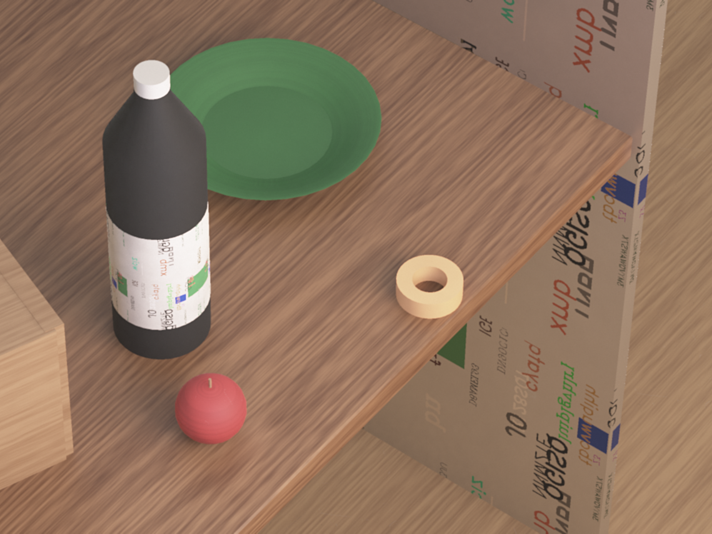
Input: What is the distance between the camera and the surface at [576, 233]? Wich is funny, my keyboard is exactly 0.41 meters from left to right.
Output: about 3.33 meters
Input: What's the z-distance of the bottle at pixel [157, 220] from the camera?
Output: about 2.85 meters
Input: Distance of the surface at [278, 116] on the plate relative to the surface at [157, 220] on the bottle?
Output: about 0.36 meters
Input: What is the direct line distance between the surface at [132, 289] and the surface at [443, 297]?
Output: about 0.29 meters
